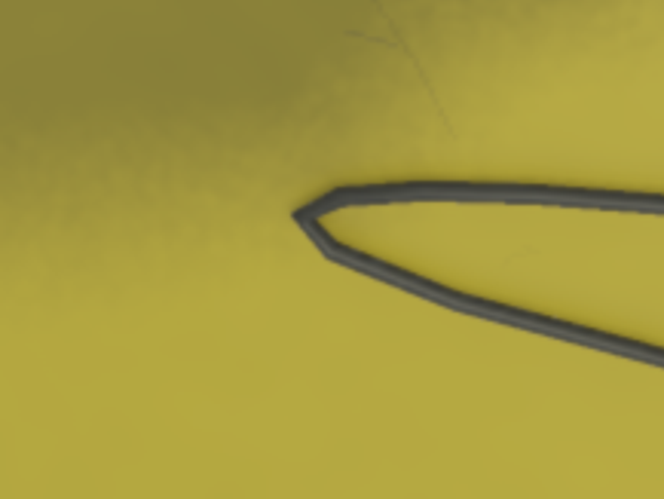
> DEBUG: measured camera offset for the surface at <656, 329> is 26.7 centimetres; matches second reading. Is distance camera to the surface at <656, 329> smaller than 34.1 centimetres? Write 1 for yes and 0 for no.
1
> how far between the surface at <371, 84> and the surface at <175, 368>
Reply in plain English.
Straight-line distance, the surface at <371, 84> to the surface at <175, 368>: 6.9 centimetres.
